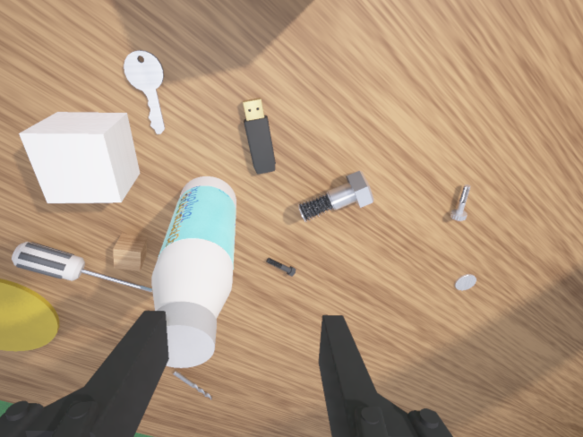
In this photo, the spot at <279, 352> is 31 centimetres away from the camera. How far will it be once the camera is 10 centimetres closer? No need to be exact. That would be 21 centimetres.
